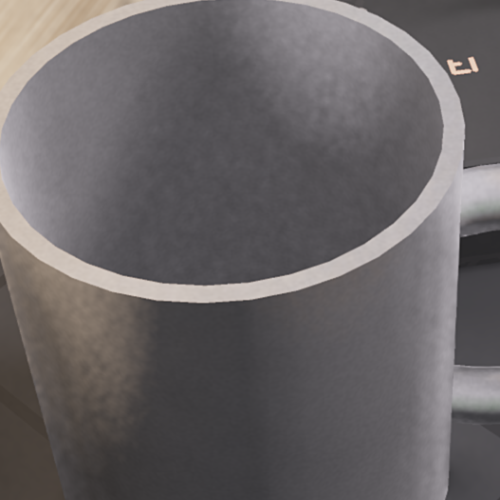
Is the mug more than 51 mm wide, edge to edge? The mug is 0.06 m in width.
yes
